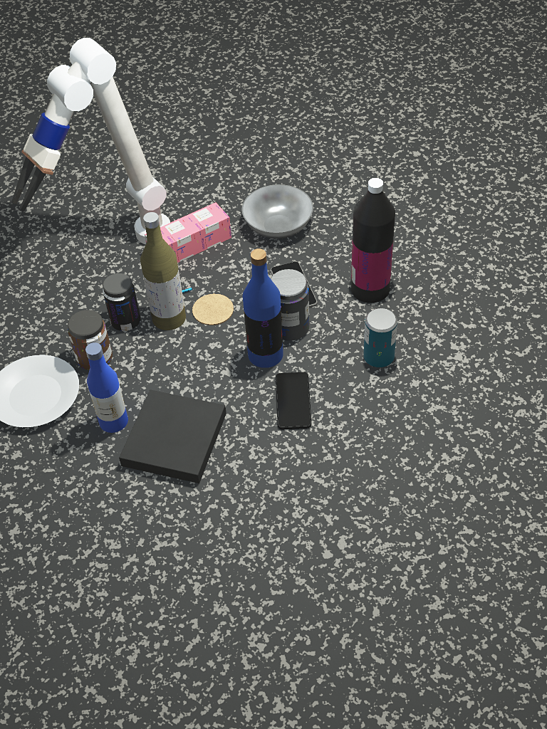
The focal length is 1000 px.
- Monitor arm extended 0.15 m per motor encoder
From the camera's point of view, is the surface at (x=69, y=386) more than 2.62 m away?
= No
